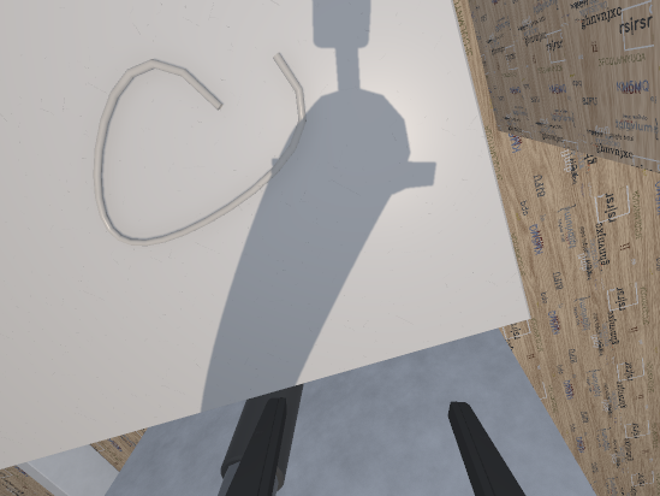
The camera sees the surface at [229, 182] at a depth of 12.1 inches.
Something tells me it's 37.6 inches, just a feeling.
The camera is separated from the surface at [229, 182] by 12.1 inches.
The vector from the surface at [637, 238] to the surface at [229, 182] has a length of 57.6 inches.
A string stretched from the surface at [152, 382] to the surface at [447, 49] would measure 18.6 inches.
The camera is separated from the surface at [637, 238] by 46.4 inches.
